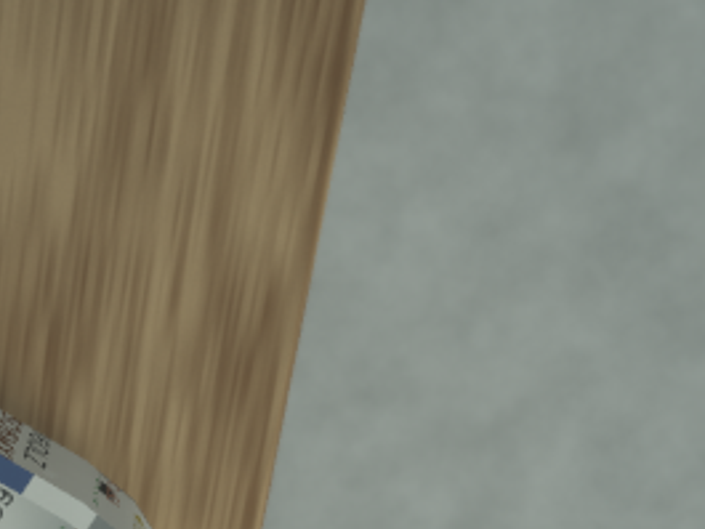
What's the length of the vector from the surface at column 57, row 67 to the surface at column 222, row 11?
~3.7 cm.

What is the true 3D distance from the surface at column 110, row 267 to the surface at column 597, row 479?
~81.2 cm.

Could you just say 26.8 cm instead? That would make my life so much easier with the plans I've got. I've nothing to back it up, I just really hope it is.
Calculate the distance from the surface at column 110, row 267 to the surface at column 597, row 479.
~81.2 cm.

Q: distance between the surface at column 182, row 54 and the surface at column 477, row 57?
~68.1 cm.

